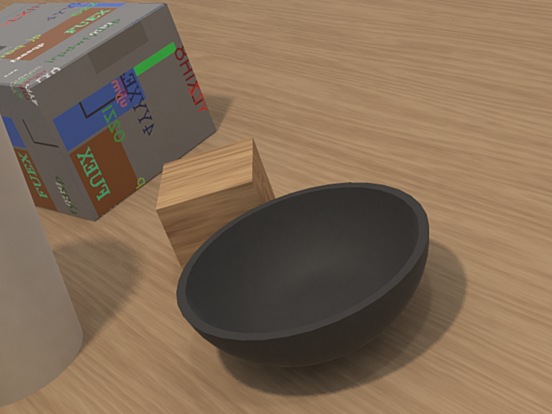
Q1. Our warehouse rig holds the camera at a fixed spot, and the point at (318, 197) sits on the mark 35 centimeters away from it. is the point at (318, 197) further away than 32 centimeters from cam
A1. Yes

